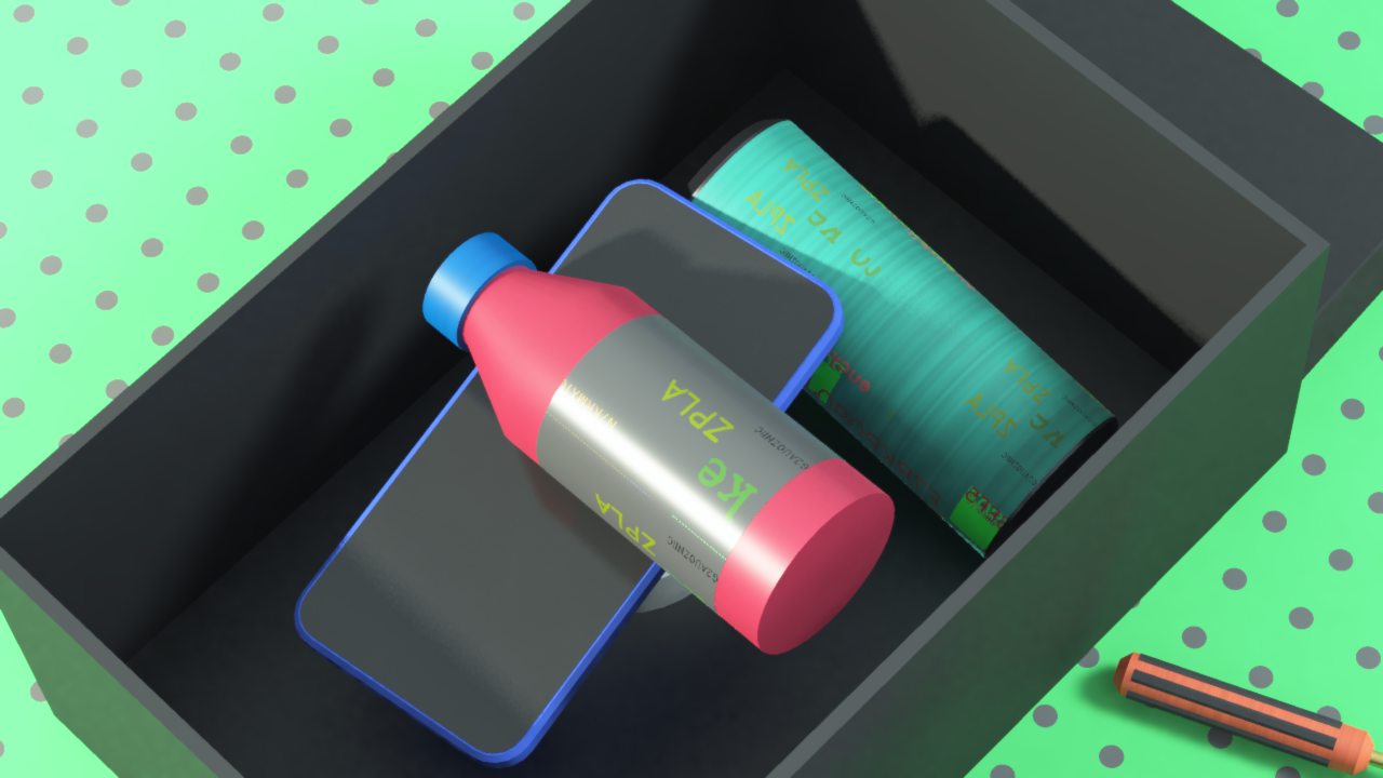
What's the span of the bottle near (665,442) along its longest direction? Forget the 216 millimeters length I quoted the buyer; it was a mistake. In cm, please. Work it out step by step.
Depth: about 98.2 cm
Edges: (445, 260), (853, 596)
Size in pixels = sqrt((853 - 445)^2 + (596 - 260)^2) = 529 px
Focal length: about 3750 px
Real size = depth * size in pixels / focal length = 98.2 * 529 / 3750 = 13.9 cm
